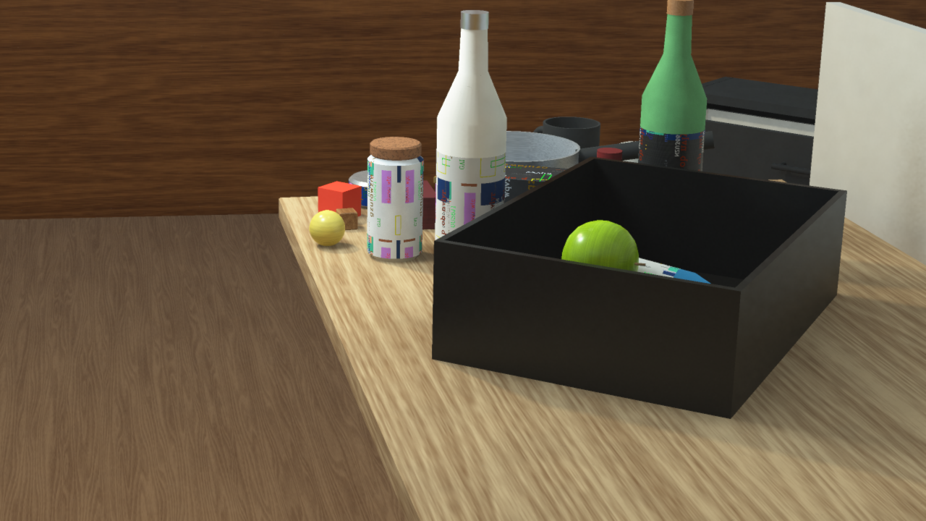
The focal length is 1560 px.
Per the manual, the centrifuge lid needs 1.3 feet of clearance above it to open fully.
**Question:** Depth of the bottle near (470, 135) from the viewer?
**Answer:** 5.5 feet

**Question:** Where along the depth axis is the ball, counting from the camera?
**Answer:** 6 feet

